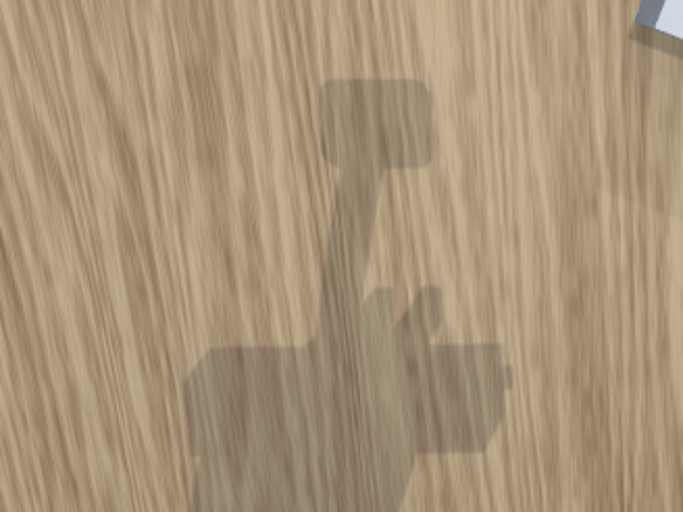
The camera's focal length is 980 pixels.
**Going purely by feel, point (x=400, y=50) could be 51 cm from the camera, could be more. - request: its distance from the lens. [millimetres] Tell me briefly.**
Its depth is about 396 mm.

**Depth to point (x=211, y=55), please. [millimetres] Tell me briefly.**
Somewhere near 407 mm.

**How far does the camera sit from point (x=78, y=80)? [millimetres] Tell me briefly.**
Depth: 418 mm.

